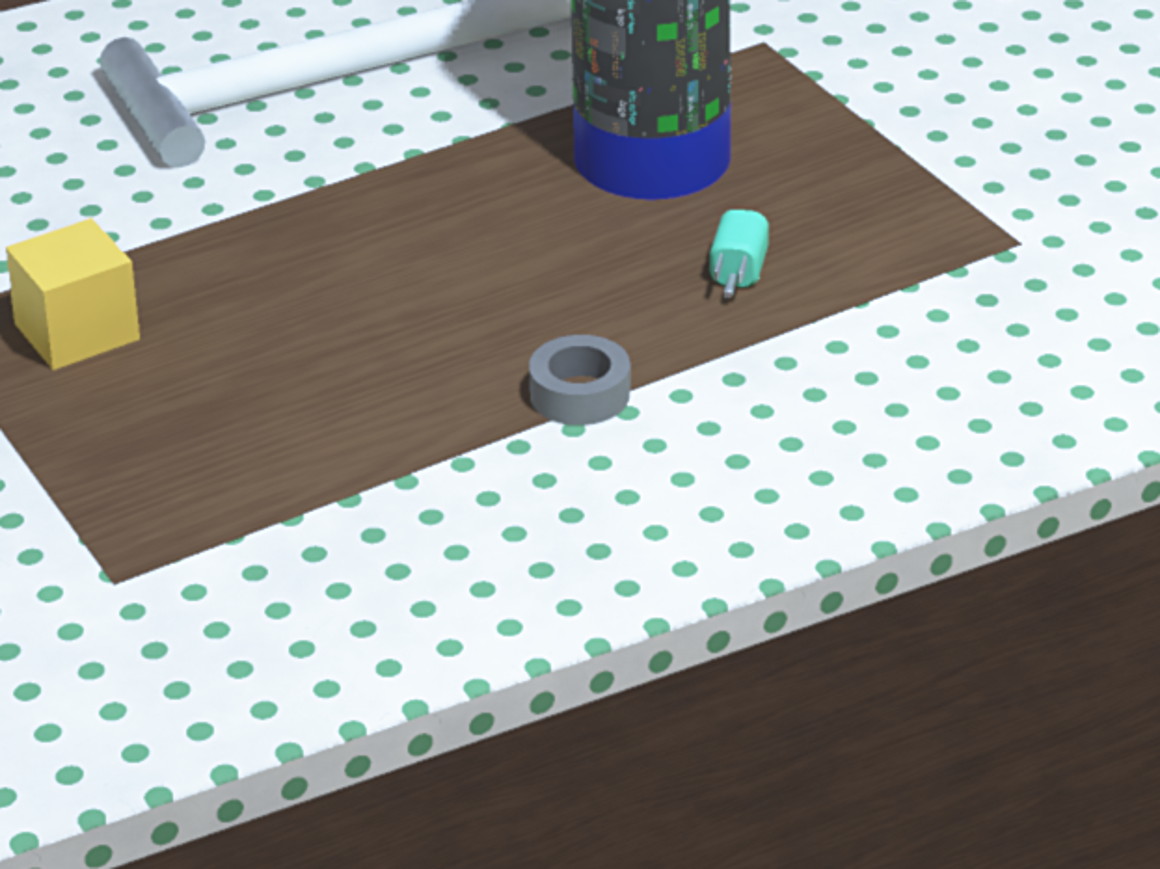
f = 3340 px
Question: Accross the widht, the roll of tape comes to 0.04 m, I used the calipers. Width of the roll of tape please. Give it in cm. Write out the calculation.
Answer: Real span ≈ 4.0 cm, as given
Answer: 4.0 cm
